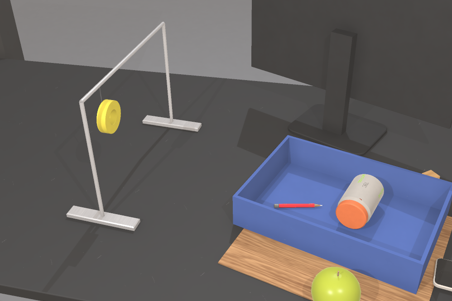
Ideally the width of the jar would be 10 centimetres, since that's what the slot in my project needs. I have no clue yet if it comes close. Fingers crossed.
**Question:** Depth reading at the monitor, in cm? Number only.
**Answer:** 129.3

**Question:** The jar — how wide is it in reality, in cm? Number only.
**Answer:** 6.7

